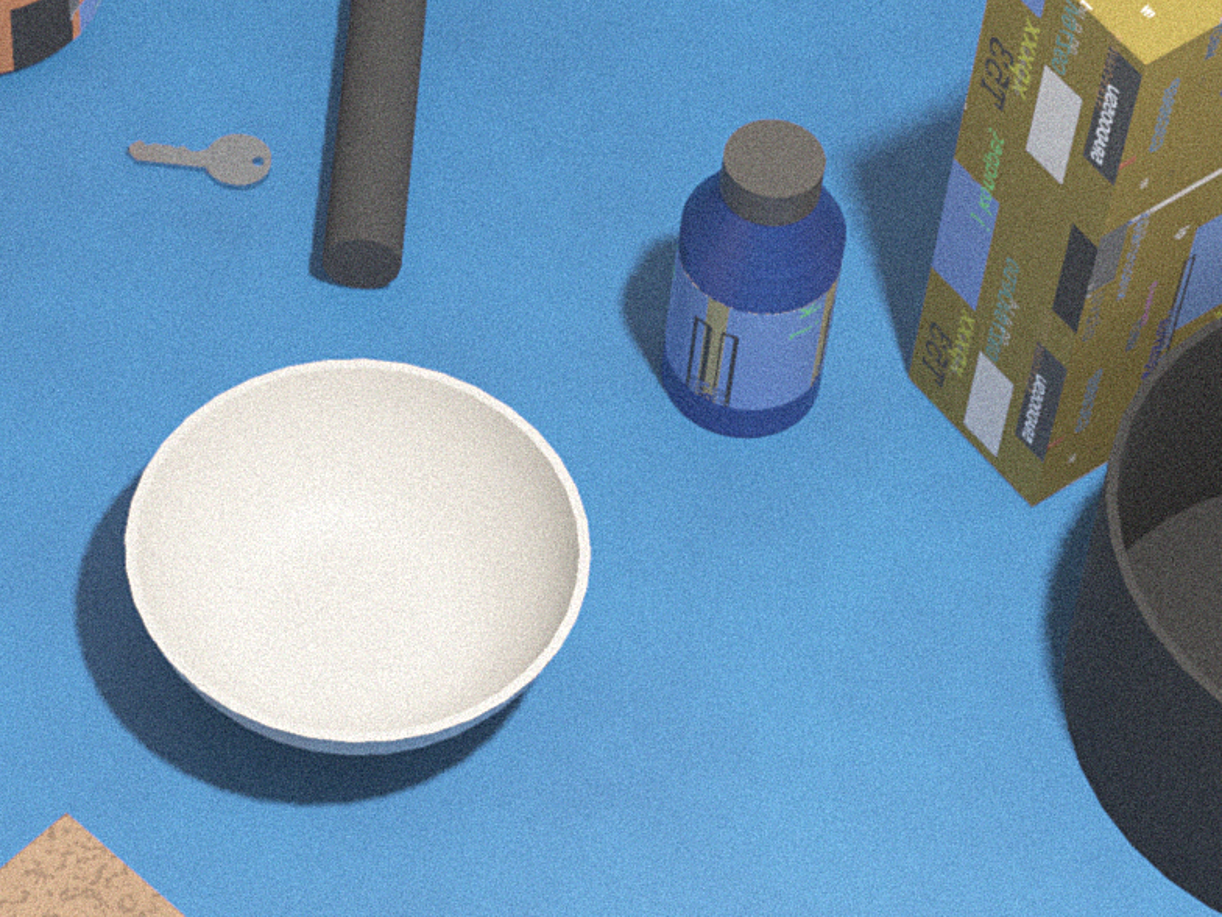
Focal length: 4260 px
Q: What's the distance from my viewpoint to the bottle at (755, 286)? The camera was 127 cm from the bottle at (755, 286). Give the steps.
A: Distance from the camera = 127.0 cm (your figure)
No estimate is needed, so the answer is 127.0 cm.
